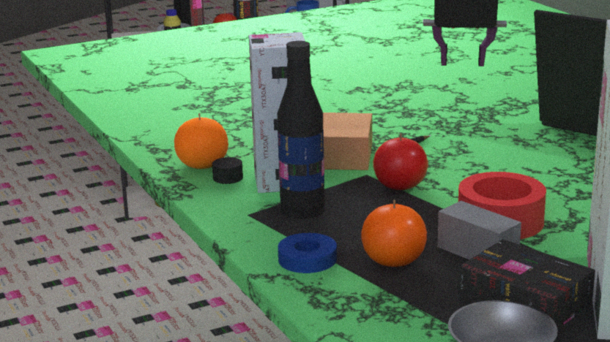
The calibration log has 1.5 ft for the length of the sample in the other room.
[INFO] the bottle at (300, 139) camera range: 5 ft
